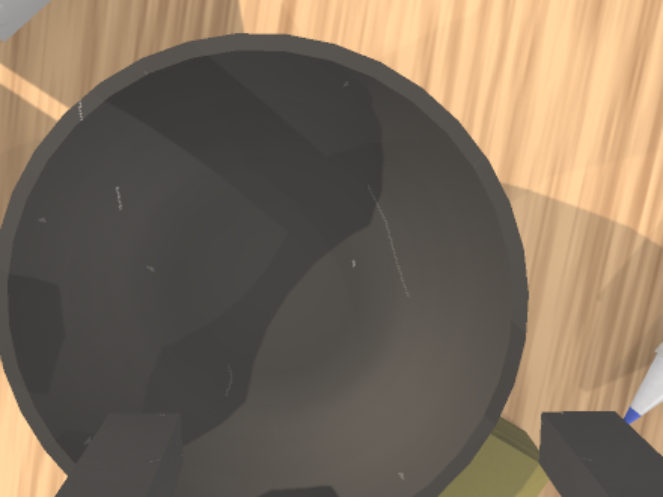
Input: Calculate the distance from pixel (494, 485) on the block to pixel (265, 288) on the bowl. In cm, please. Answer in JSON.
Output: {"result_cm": 6.3}
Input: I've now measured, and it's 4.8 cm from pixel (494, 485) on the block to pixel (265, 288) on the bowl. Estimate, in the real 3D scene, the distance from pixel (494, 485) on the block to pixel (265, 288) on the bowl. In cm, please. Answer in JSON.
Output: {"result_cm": 4.8}
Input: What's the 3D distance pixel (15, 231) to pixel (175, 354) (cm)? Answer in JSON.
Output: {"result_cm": 3.6}
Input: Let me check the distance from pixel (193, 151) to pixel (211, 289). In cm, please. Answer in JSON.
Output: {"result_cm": 2.3}
